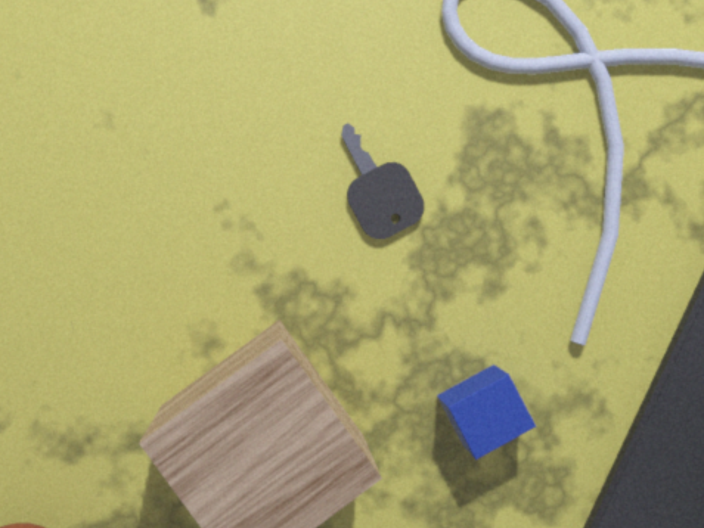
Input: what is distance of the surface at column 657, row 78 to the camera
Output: 0.336 m
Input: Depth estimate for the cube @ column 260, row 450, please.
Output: 0.271 m
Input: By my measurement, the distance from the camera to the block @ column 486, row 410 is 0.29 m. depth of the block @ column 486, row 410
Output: 0.29 m
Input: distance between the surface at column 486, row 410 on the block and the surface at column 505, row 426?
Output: 0.009 m
